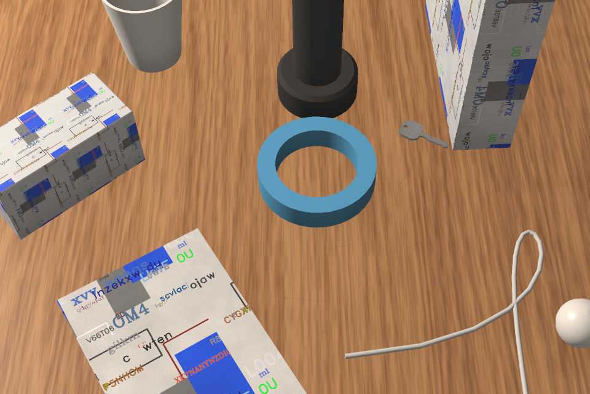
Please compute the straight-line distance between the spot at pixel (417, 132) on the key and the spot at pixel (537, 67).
Around 6.1 inches, point to point.
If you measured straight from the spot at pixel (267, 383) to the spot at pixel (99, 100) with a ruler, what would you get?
Estimated: 11.5 inches.
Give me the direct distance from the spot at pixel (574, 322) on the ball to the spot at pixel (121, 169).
About 16.6 inches.
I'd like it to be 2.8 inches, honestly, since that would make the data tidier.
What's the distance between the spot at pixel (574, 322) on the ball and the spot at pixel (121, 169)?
They're about 16.6 inches apart.
